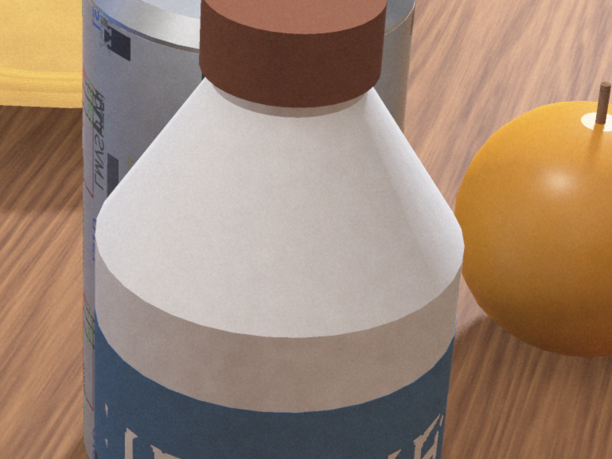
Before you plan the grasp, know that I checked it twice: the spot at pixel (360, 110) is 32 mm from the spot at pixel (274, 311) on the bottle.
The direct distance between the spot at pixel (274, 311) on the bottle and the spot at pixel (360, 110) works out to 32 mm.
